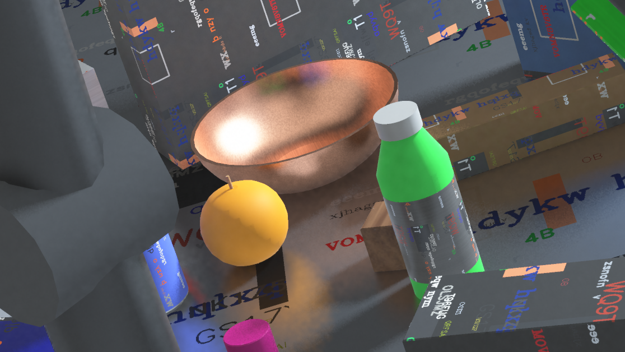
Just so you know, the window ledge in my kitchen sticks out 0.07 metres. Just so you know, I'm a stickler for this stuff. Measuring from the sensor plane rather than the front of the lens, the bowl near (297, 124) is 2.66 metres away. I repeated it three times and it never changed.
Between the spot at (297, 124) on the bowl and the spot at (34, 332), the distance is 0.42 metres.
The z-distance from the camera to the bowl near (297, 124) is 2.66 metres.
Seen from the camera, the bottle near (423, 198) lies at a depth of 2.23 metres.
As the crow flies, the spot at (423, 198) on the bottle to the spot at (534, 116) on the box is 0.27 metres.
